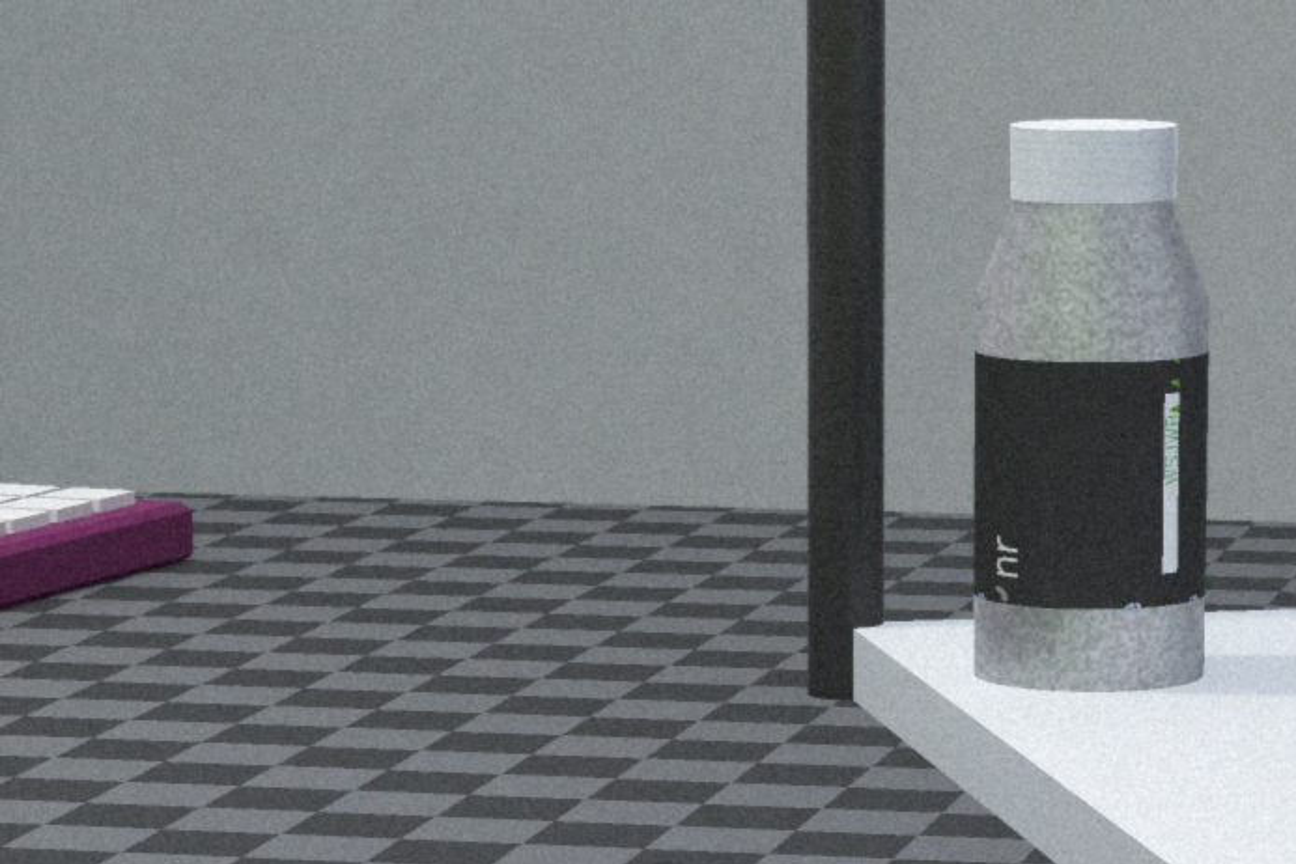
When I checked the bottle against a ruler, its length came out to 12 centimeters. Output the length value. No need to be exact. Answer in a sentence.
The true length of the bottle, not its pixel size, is 12 centimeters.

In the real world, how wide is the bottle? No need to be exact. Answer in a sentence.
The true width of the bottle is 5 centimeters.

